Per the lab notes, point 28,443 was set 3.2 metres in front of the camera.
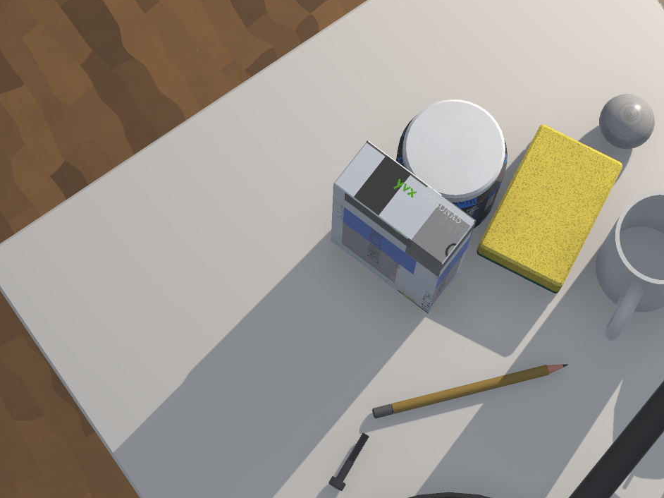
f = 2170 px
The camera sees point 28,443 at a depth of 3.2 metres.
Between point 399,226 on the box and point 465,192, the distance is 0.11 metres.
